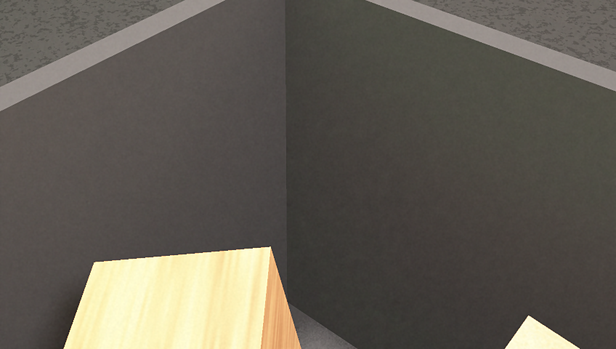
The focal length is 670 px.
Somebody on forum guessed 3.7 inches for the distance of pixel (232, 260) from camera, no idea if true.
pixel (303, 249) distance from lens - 11.4 inches
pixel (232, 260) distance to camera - 5.5 inches
